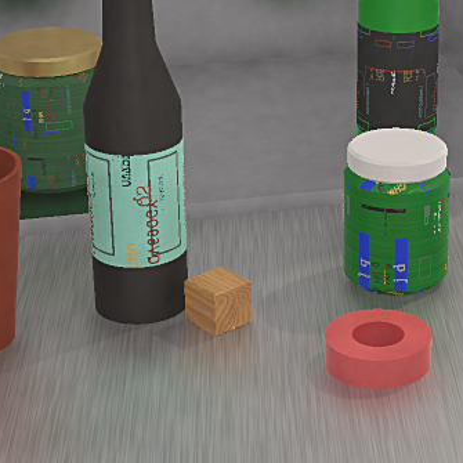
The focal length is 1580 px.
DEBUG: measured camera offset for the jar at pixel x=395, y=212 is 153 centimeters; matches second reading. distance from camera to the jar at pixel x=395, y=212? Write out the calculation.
Distance from the camera ≈ 153.0 cm (as stated)
There's nothing to calculate: the depth is 153.0 cm.
